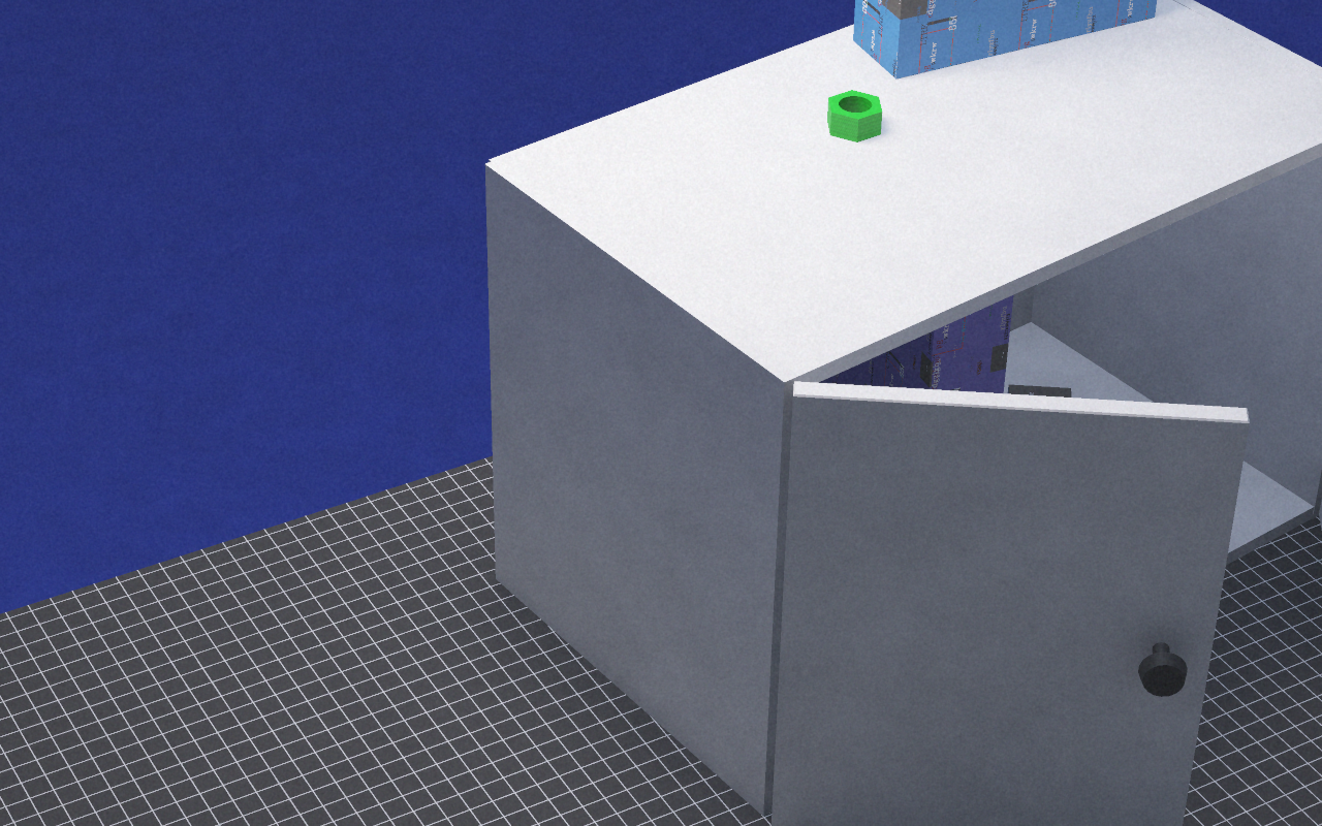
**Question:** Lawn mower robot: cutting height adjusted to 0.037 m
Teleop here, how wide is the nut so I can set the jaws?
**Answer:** Probably around 0.03 m.

